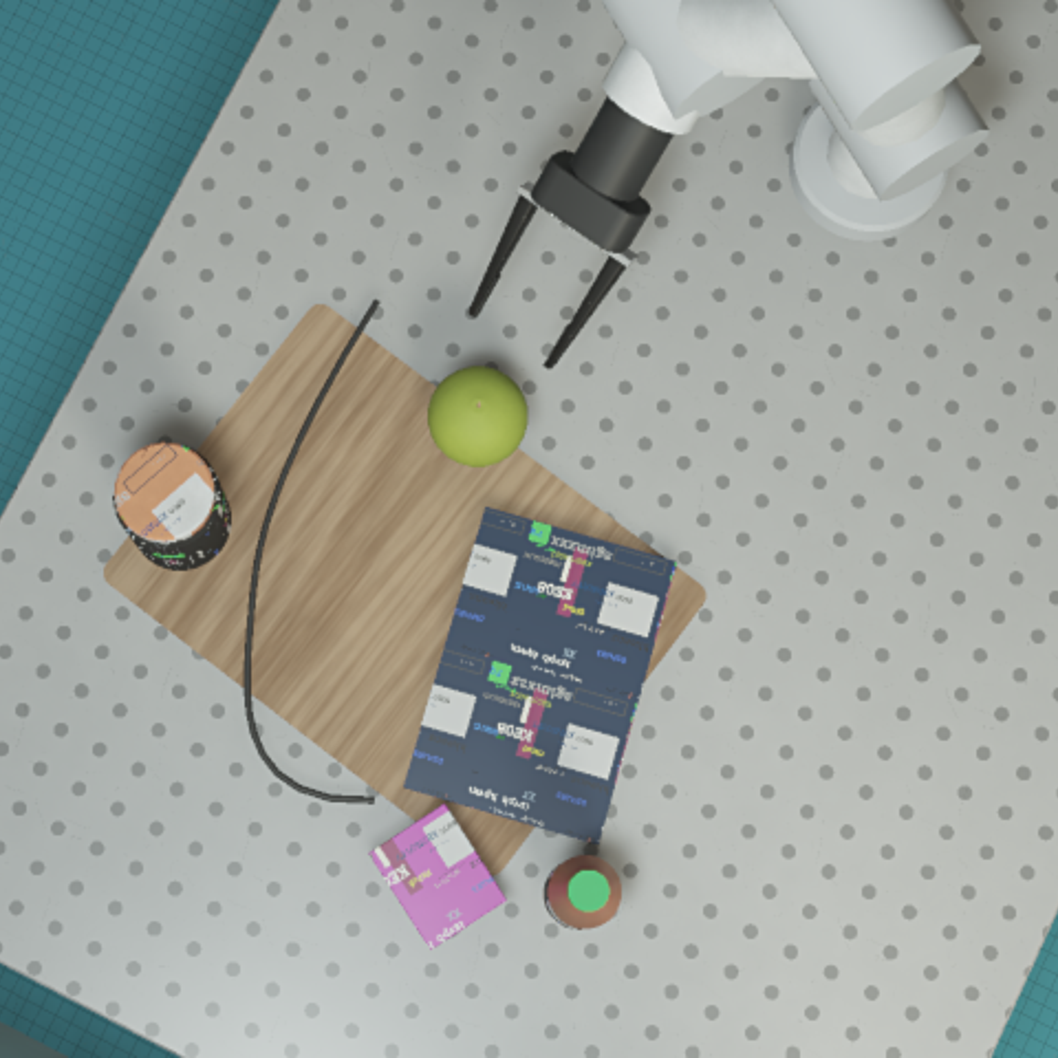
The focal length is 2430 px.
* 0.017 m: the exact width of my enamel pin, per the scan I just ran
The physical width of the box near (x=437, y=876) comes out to 0.07 m.
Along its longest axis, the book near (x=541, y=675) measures 0.23 m.
